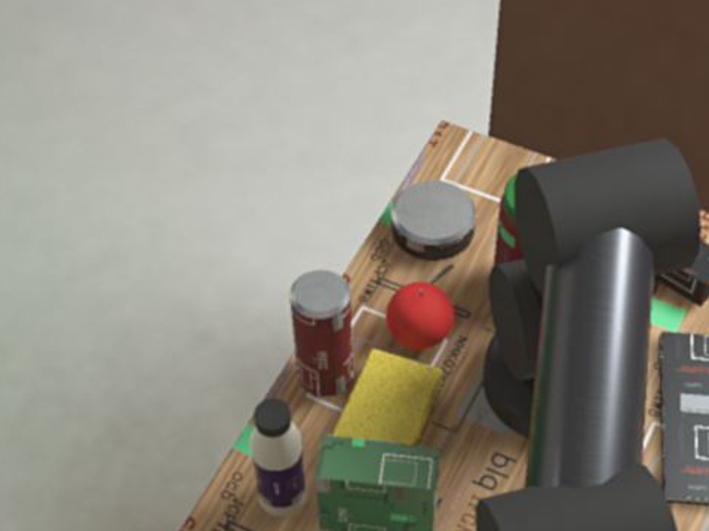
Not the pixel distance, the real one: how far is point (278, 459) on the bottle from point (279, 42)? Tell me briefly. roughly 1573 mm
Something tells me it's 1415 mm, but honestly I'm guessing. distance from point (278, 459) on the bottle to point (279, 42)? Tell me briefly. Approximately 1573 mm.
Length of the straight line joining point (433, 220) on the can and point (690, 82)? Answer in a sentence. My estimate is 379 mm.
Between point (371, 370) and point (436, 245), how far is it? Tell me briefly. About 159 mm, straight-line.
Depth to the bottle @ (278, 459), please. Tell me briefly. Roughly 1130 mm from the viewpoint.
